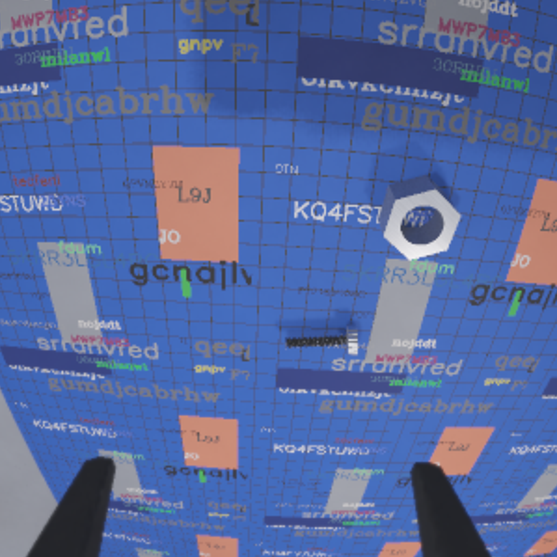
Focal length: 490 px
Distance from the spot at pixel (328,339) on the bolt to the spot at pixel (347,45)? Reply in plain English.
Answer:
Roughly 18 cm in a straight line.
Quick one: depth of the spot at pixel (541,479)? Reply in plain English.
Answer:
Its depth is about 43.6 cm.
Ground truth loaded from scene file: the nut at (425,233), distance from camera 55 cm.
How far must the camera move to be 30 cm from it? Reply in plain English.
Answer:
That would be 25 cm.
